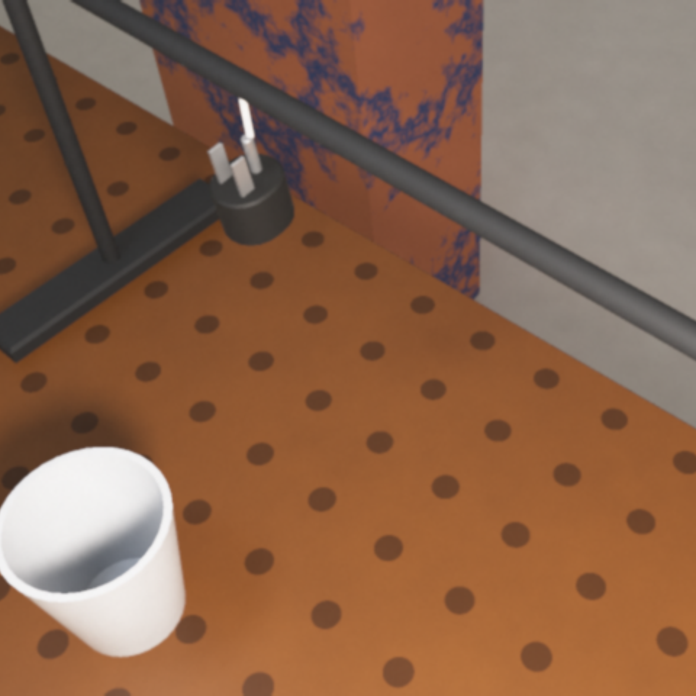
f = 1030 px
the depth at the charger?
407 millimeters
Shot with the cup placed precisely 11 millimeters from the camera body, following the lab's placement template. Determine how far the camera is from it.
I think there's been a mix-up: it looks like 468 millimeters, not 11 millimeters.
